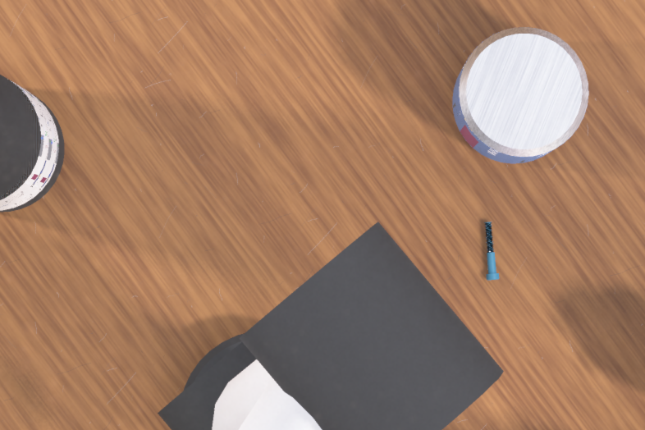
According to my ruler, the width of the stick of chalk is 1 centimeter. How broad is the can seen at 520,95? about 7 centimeters
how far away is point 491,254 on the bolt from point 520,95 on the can about 14 centimeters
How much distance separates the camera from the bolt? about 190 centimeters
